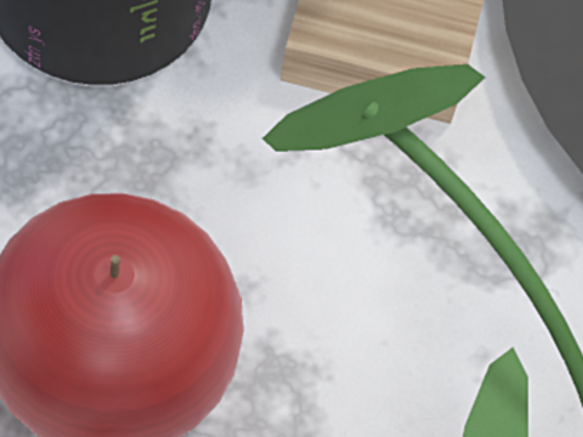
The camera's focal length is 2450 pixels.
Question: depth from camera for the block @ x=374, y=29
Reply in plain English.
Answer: I'd say 77.5 cm.

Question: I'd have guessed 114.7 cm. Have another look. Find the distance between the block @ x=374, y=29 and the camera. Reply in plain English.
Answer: Depth: 77.5 cm.

